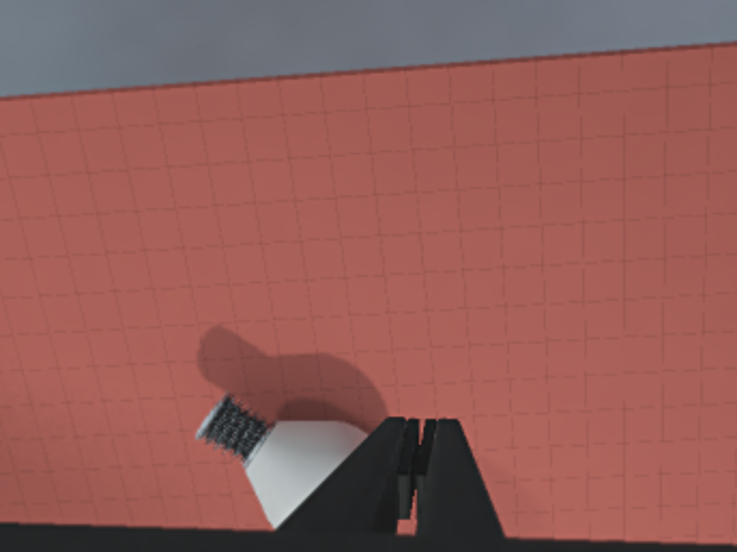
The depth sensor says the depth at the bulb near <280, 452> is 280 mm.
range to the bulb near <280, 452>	280 mm
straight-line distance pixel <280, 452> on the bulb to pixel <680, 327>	164 mm
